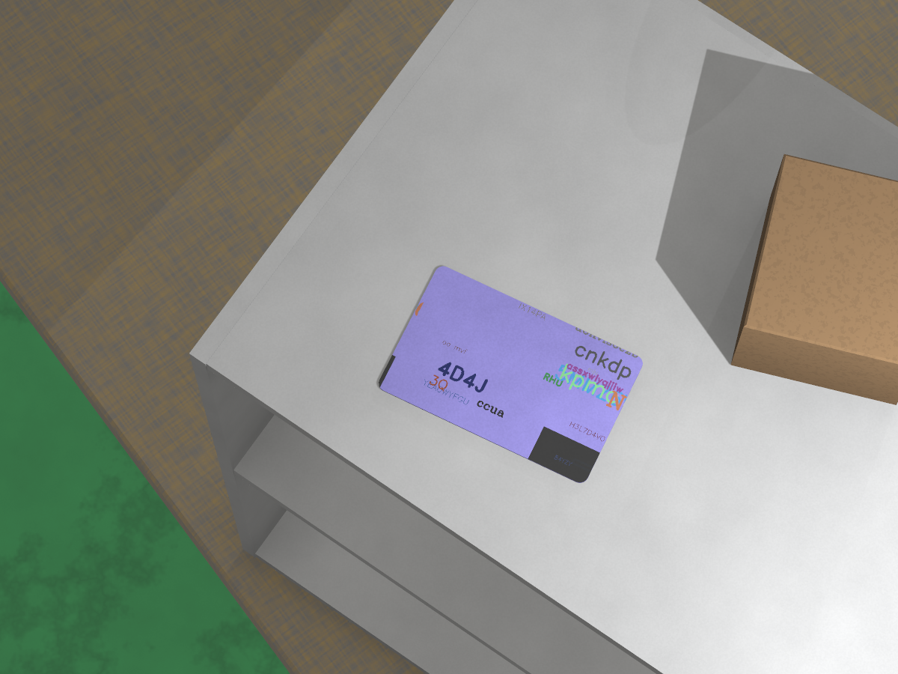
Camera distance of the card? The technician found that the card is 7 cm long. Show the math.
Physical size = 7.0 cm (as stated)
Endpoints: (407, 324), (614, 422)
Apparent size = sqrt((614 - 407)^2 + (422 - 324)^2) = 229 px
Focal length ≈ 2990 px
Distance = focal length * physical size / apparent size = 2990 * 7.0 / 229 = 91.4 cm
